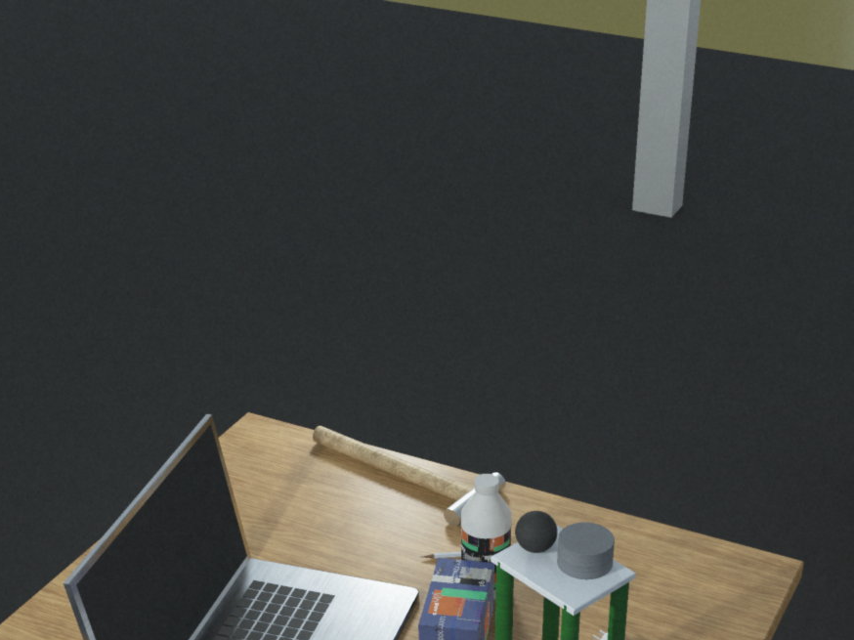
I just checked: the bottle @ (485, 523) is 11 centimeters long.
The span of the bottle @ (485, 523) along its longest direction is 11 centimeters.
